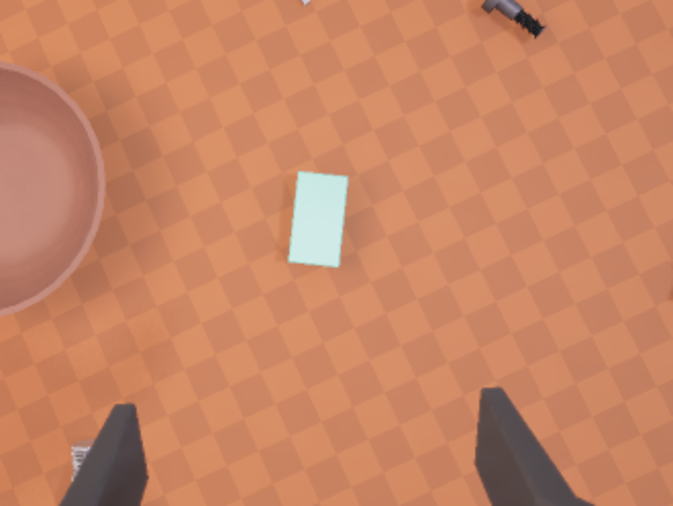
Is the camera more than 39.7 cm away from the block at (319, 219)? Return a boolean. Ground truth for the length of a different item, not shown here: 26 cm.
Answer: false
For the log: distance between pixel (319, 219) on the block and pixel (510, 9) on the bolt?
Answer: 13.4 cm
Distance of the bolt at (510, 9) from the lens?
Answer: 26.1 cm
